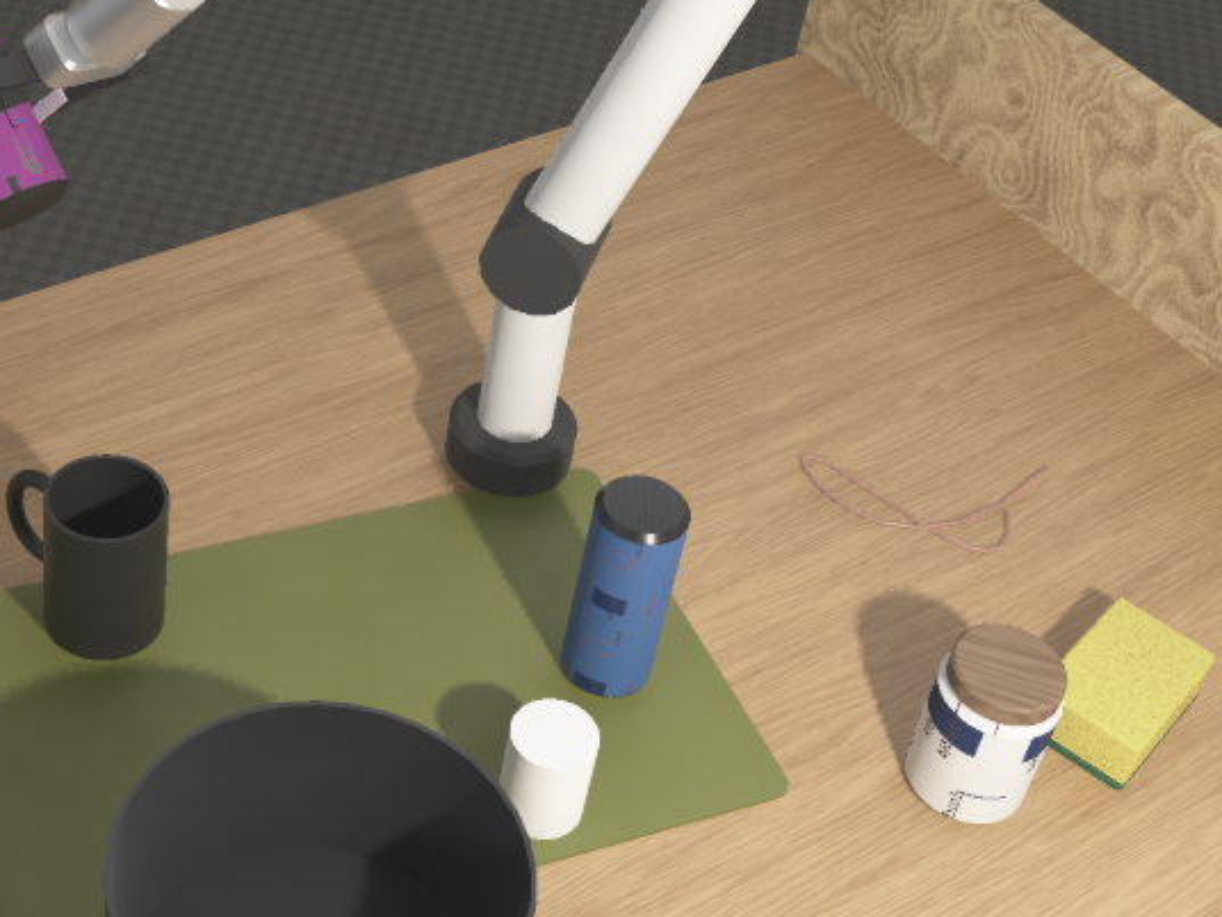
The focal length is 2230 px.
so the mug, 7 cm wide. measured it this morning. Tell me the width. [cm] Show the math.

True size ≈ 7.0 cm, as given
There's nothing to calculate: the width is 7.0 cm.
